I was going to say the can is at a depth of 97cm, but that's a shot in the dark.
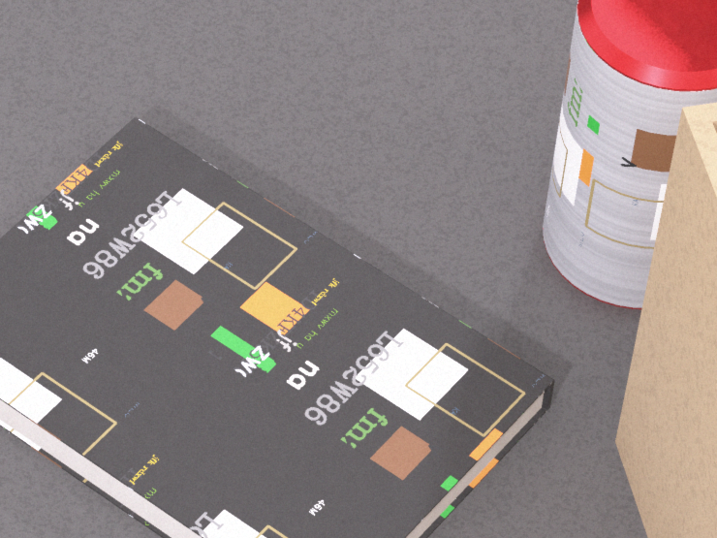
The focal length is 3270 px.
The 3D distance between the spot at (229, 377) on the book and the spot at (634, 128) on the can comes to 15.8cm.
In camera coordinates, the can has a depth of 106.5cm.
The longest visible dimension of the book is 18.4cm.
